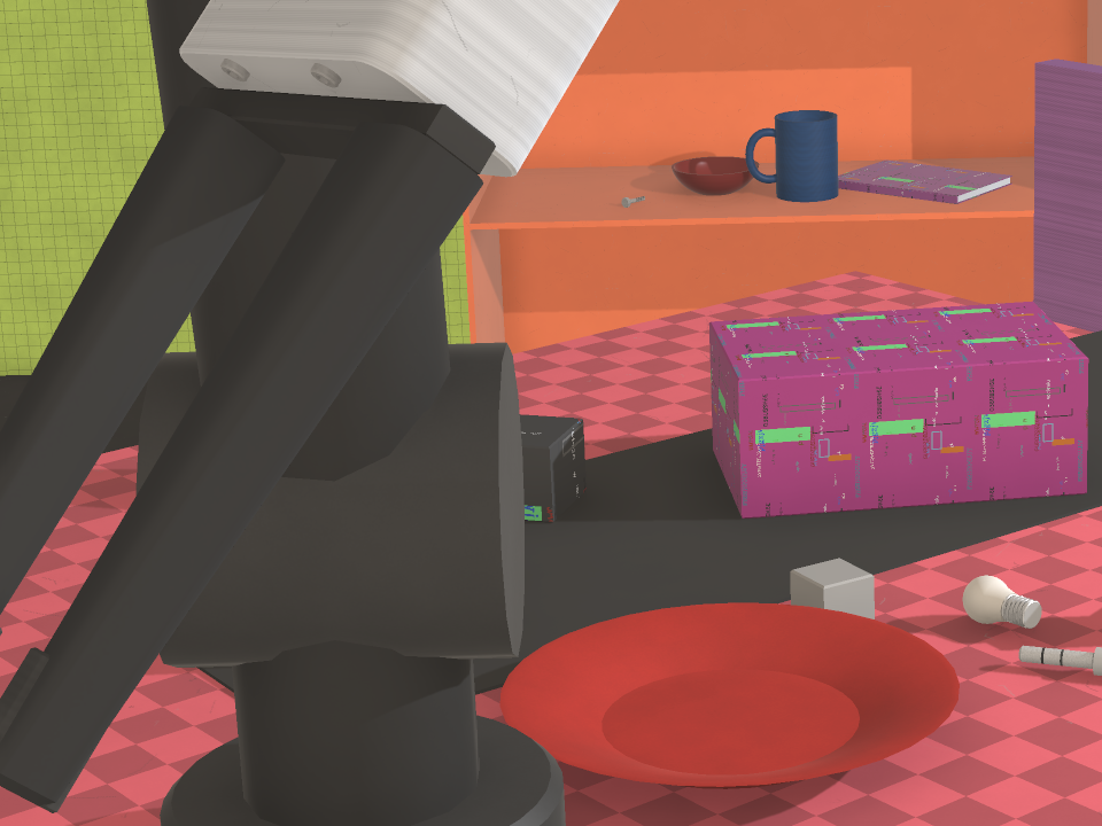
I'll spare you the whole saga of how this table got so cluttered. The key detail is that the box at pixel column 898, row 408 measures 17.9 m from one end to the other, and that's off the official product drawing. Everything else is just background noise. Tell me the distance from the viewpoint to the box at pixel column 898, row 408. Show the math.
17.9 m can't be right, so I'll go by the picture.
True size ~ 17.9 cm
Edges: (712, 421), (1087, 397)
Size in pixels = sqrt((1087 - 712)**2 + (421 - 397)**2) = 376 px
Focal length ~ 2660 px
Depth = focal length * true size / size in pixels = 2660 * 17.9 / 376 = 126.6 cm
